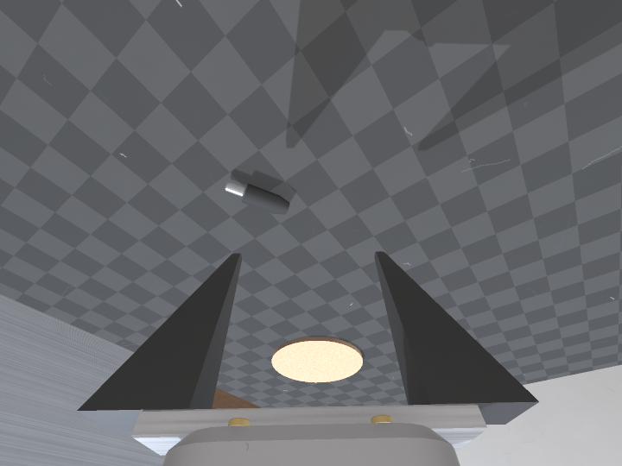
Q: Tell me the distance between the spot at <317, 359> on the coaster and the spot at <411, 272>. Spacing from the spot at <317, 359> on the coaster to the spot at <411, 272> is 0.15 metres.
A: Straight line: 0.15 metres.
